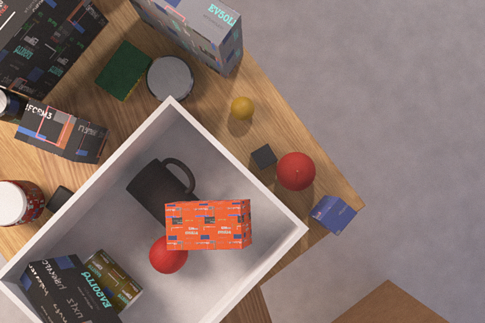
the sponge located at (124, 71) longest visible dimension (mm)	93
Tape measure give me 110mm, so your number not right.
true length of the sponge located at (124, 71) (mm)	110
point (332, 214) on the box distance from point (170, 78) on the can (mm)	460
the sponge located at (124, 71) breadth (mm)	76
